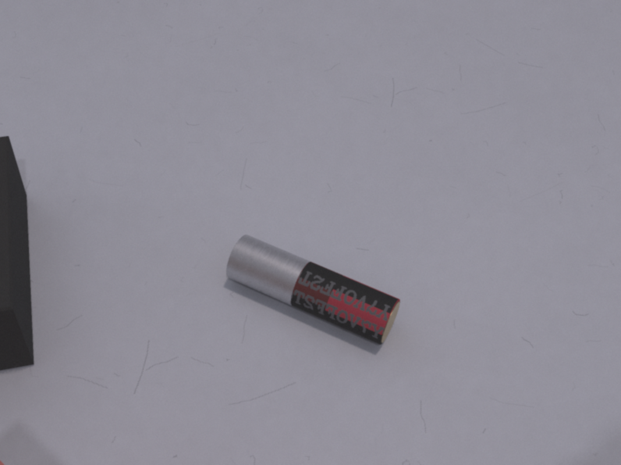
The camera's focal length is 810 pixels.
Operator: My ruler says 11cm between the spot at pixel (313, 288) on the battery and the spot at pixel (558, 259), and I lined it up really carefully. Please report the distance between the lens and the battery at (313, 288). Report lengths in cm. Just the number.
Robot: 30.3
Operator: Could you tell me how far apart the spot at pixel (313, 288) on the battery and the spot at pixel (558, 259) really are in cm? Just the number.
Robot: 11
